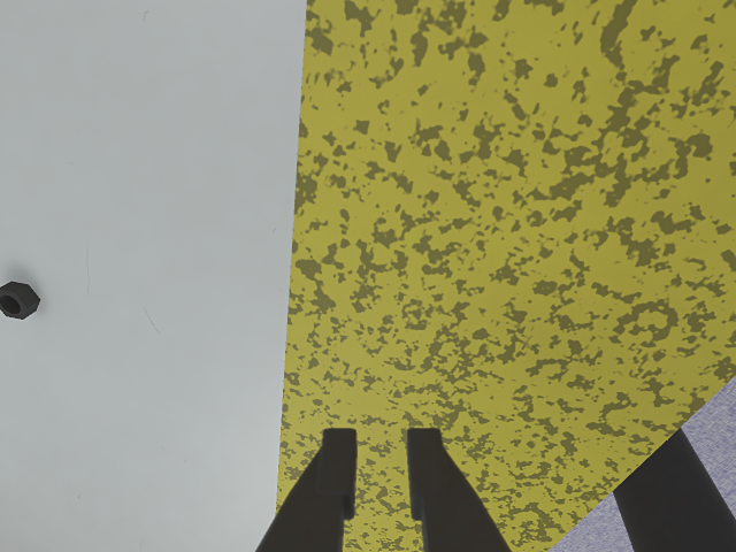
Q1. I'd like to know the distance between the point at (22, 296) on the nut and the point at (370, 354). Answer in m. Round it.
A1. about 0.17 m

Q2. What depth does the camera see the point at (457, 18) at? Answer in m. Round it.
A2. about 0.14 m

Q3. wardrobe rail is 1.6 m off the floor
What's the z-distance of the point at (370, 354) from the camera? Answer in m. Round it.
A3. about 0.21 m

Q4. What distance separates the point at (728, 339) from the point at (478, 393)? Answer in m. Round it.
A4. about 0.1 m

